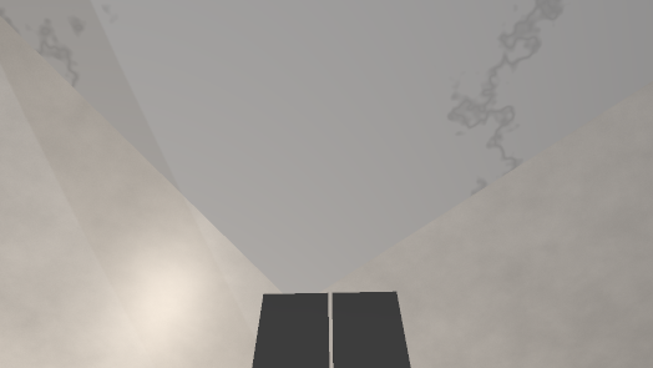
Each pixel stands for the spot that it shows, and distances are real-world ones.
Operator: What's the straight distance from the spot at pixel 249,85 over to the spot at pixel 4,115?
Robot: approx. 17.7cm
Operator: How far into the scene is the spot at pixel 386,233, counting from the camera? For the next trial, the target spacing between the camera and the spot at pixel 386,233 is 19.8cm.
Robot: approx. 44.8cm
